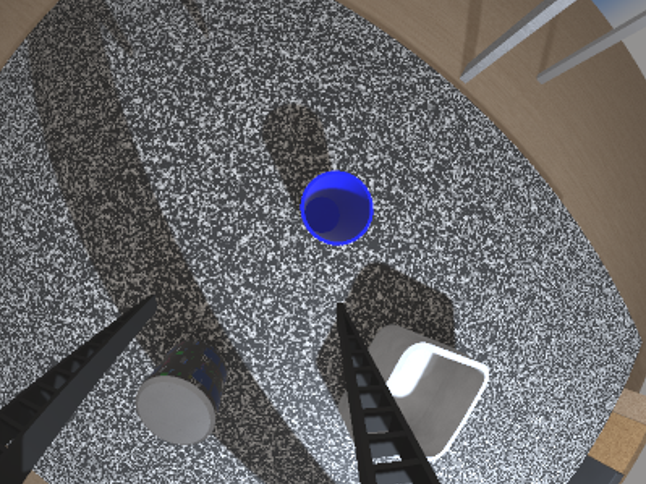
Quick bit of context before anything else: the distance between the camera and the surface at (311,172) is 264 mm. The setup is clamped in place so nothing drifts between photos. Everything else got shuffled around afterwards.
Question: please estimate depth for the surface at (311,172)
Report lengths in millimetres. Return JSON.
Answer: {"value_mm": 264}

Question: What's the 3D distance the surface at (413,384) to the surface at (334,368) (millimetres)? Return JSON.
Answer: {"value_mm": 87}

